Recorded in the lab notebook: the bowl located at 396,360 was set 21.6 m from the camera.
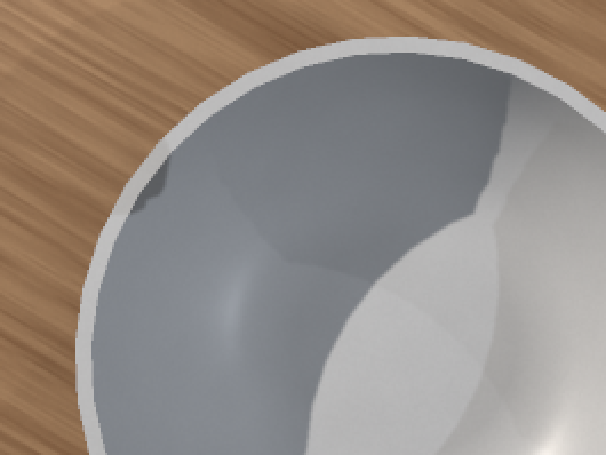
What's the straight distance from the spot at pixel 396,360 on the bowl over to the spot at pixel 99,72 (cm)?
9 cm
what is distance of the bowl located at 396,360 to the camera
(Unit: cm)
That 21.6 m doesn't fit this picture. I'd estimate 21.6 cm.
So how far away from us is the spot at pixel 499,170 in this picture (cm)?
20.6 cm
